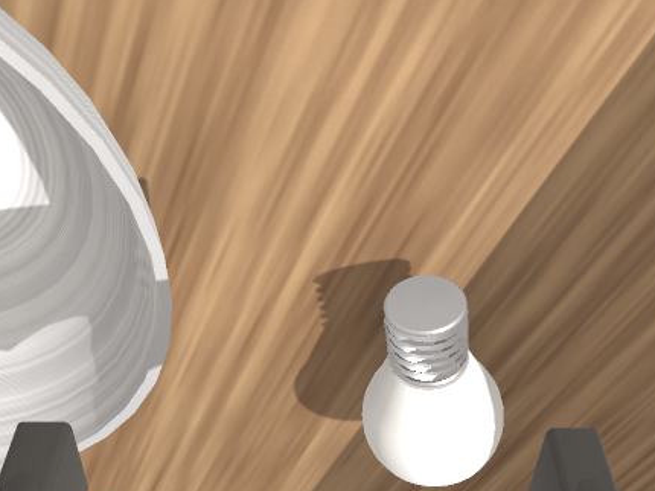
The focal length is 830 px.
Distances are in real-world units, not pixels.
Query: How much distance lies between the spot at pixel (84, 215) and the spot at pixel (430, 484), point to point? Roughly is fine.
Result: 6 inches.
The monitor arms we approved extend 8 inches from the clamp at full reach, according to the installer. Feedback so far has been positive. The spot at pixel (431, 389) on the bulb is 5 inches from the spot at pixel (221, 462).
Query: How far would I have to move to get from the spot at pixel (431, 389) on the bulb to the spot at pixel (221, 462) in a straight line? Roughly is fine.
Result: 5 inches.
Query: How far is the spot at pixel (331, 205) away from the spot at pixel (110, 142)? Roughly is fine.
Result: 3 inches.
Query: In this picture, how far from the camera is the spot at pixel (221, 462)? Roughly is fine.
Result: 13 inches.
